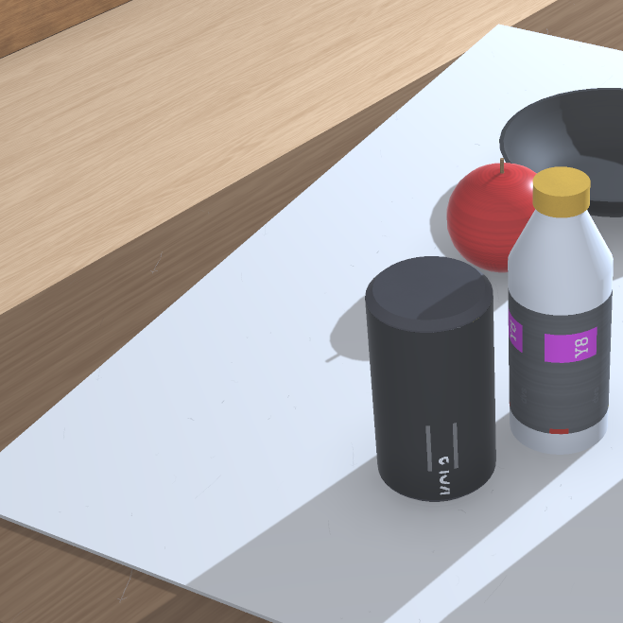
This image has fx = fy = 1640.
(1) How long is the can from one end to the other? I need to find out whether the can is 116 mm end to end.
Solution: 133 mm, roughly.
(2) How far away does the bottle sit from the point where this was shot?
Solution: Close to 871 mm.
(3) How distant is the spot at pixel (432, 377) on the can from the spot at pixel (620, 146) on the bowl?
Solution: Roughly 407 mm in a straight line.
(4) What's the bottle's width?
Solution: Approximately 55 mm.
